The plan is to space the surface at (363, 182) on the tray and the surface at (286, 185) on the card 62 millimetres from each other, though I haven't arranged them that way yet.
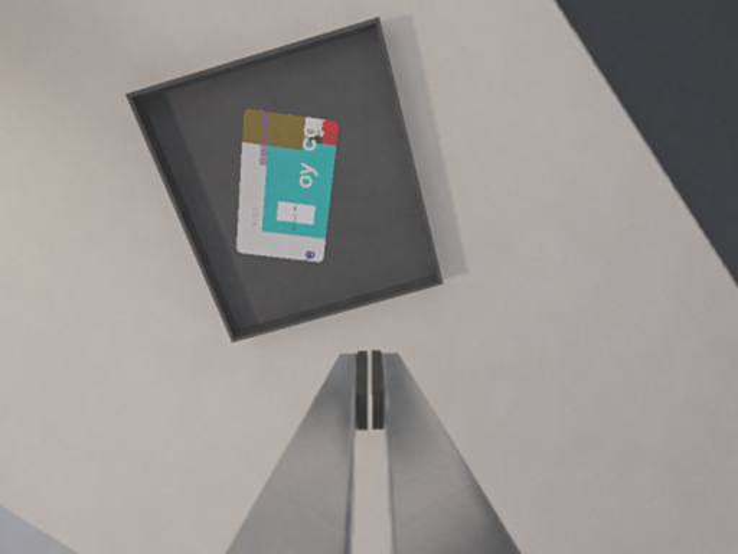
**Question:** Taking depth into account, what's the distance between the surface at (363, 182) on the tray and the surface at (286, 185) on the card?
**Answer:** 47 millimetres

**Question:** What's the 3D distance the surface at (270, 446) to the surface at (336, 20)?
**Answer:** 288 millimetres

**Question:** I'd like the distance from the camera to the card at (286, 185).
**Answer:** 293 millimetres

